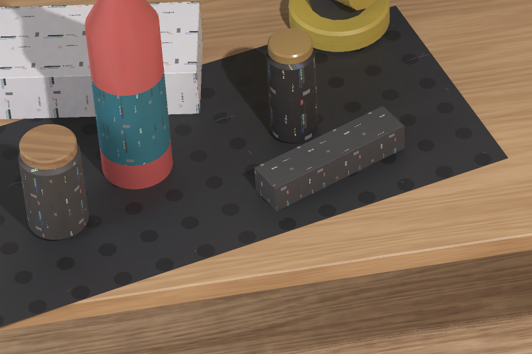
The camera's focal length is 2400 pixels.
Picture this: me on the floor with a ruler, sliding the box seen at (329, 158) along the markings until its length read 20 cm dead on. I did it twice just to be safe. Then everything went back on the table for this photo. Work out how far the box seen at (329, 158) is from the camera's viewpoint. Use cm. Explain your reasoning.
Actual size: about 20.0 cm (your figure)
Opposite edges: (258, 192), (400, 123)
Size in pixels = sqrt((400 - 258)^2 + (192 - 123)^2) = 158 px
Distance = focal length * actual size / size in pixels = 2400 * 20.0 / 158 = 303.8 cm
